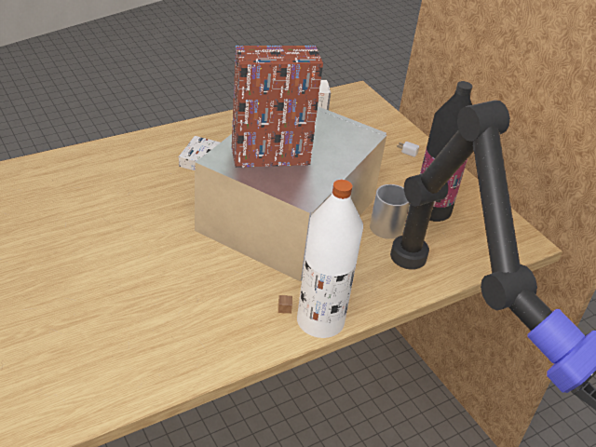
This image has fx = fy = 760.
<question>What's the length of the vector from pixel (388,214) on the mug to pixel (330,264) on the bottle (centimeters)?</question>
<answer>33.8 cm.</answer>
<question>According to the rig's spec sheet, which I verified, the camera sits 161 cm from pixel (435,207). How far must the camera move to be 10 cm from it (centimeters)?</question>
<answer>151 cm.</answer>
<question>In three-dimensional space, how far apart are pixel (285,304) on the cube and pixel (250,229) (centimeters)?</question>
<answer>16.8 cm.</answer>
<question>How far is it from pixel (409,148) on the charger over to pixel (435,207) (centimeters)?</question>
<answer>24.2 cm.</answer>
